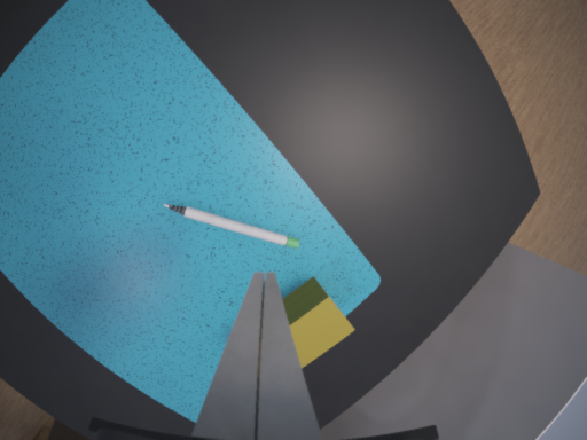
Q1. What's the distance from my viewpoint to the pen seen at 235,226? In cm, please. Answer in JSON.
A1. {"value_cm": 25.6}

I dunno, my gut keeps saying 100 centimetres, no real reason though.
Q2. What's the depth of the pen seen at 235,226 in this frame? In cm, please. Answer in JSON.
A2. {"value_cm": 25.6}

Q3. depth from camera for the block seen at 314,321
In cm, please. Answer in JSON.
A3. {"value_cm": 26}

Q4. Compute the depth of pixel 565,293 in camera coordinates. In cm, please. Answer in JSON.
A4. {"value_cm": 40.1}

